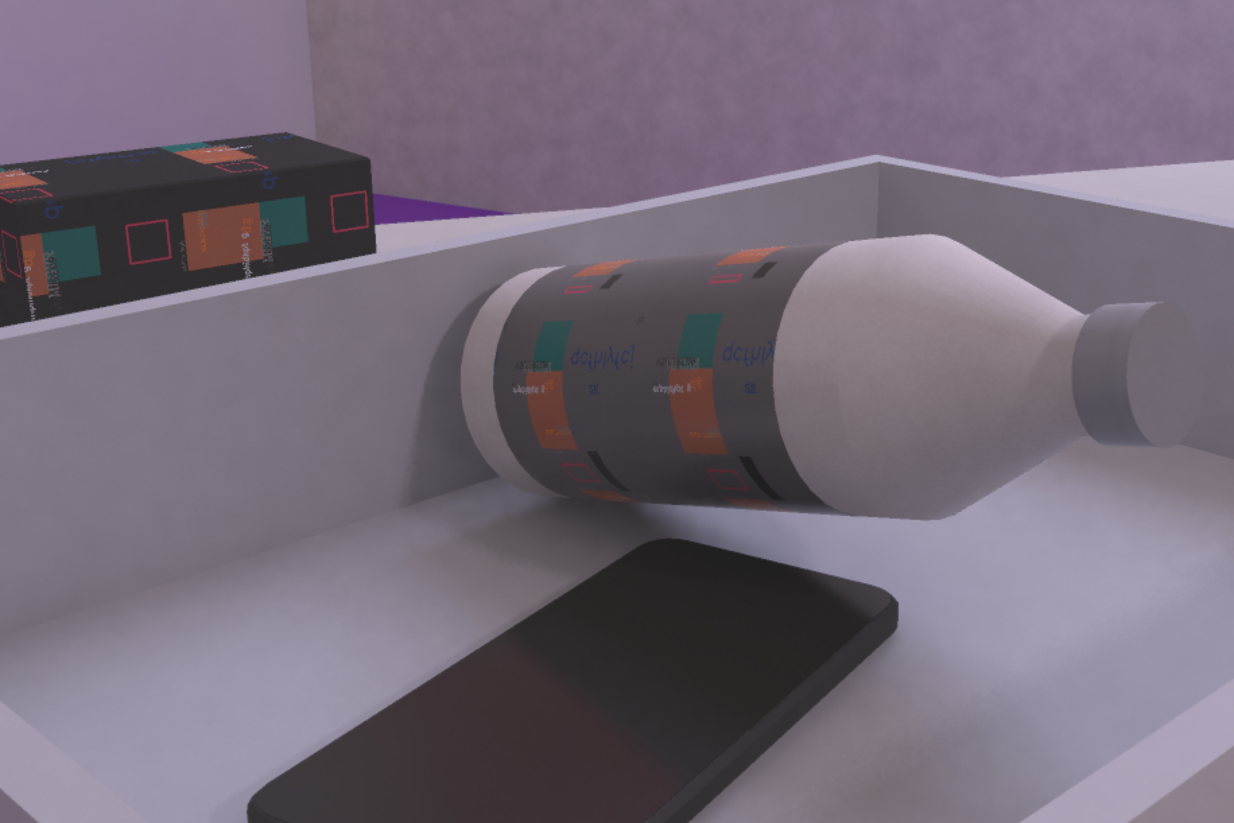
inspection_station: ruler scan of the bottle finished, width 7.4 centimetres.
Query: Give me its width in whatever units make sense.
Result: 7.4 centimetres
